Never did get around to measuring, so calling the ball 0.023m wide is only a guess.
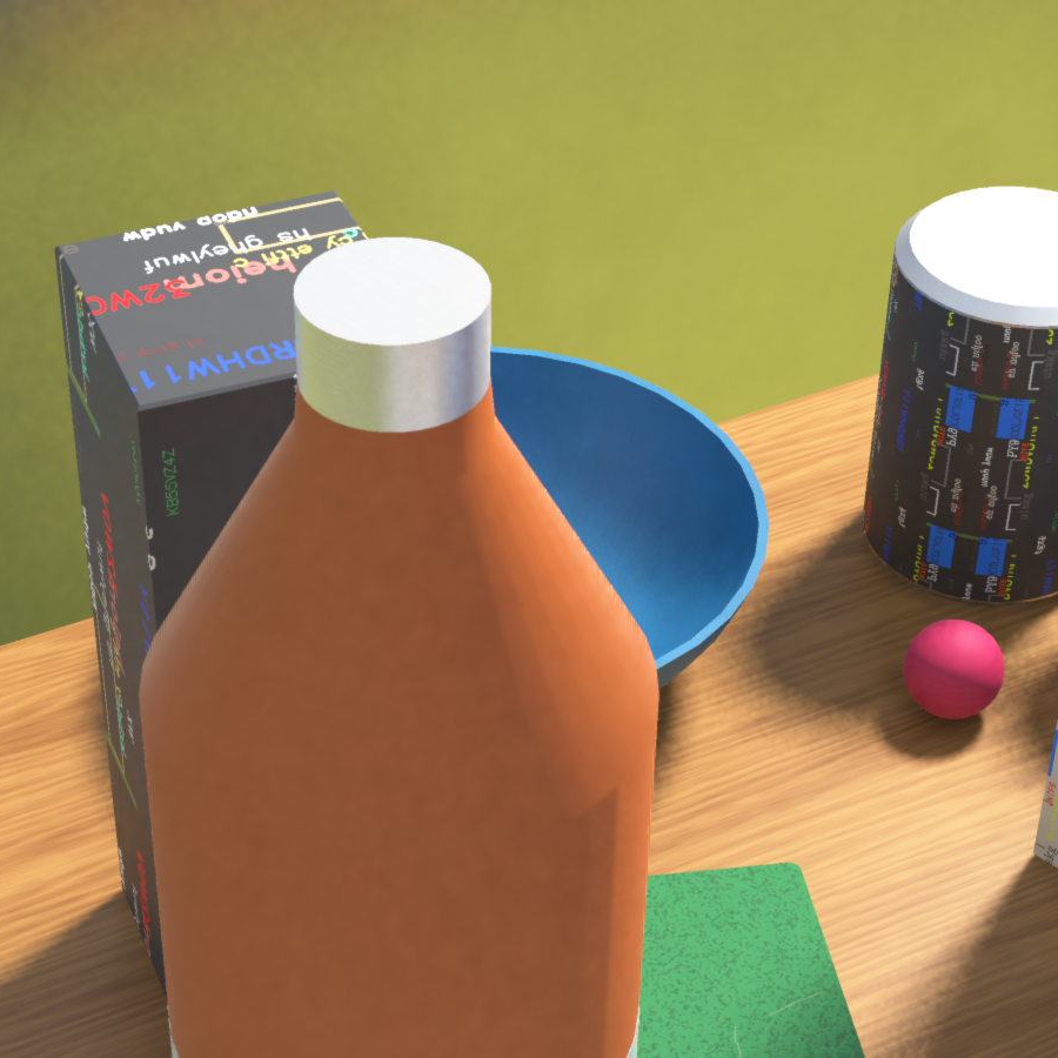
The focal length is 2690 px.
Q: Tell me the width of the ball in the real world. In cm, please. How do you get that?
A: Distance: about 77.8 cm
Opposite edges: (903, 668), (1004, 668)
Apparent size = 1004 - 903 = 101 px
Physical size = distance * apparent size / focal length = 77.8 * 101 / 2690 = 2.9 cm
